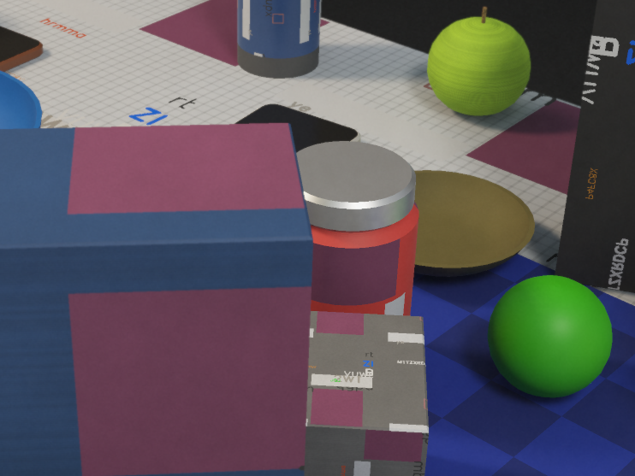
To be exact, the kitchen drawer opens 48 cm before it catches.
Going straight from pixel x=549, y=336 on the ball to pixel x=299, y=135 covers 28 cm.
